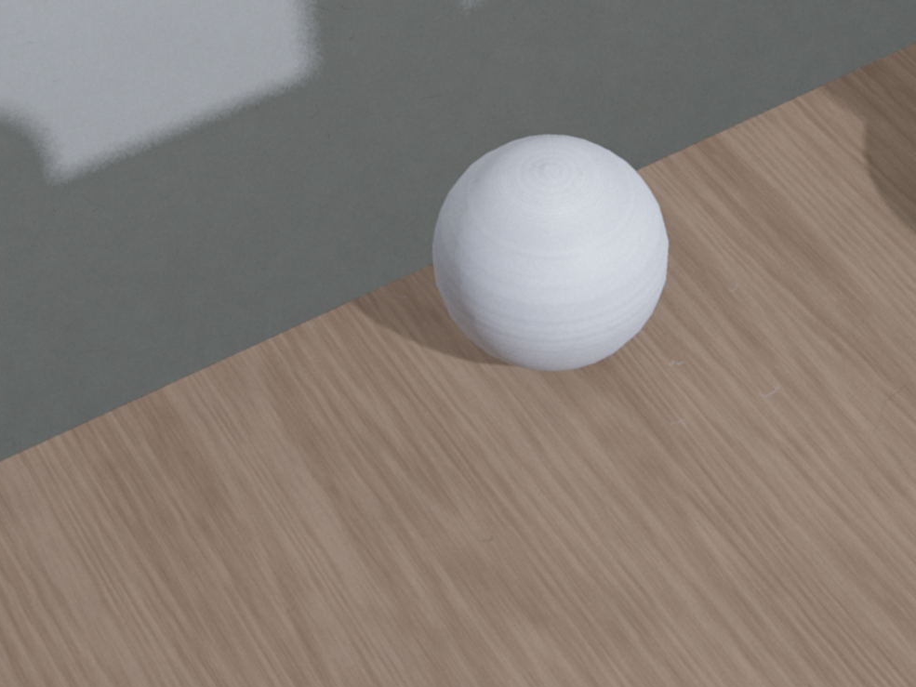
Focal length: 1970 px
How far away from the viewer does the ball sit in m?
Approx. 0.525 m
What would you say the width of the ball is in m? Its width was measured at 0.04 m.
0.04 m
